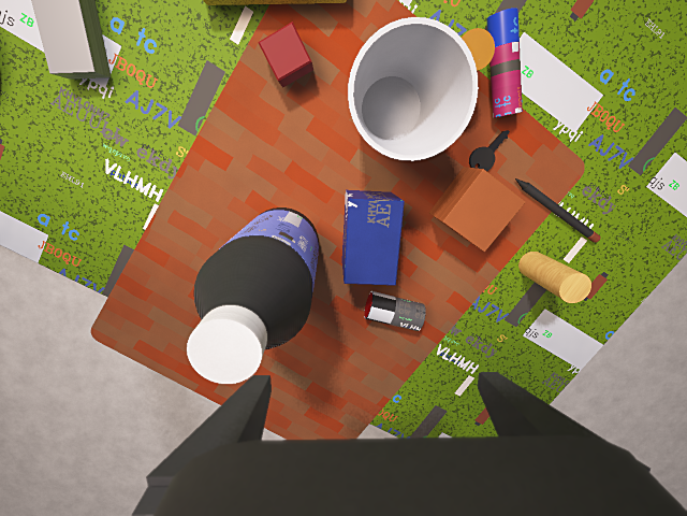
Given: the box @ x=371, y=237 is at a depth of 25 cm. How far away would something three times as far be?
75 cm

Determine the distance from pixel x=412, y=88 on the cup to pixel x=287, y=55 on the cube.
9.9 cm

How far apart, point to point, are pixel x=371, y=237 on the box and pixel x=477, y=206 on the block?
8.5 cm

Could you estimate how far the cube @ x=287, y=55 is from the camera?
24.3 cm

